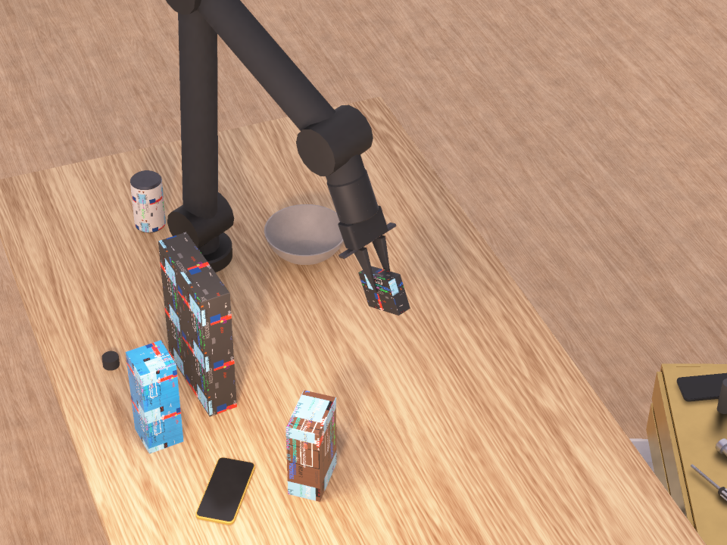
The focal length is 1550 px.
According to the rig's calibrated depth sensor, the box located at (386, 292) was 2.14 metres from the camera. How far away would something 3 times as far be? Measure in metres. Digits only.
6.42
